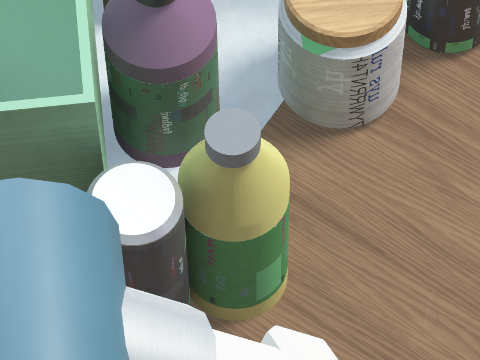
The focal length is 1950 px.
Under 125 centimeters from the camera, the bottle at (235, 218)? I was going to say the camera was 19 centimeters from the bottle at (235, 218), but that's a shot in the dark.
yes
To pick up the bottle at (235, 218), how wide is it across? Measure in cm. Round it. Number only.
6
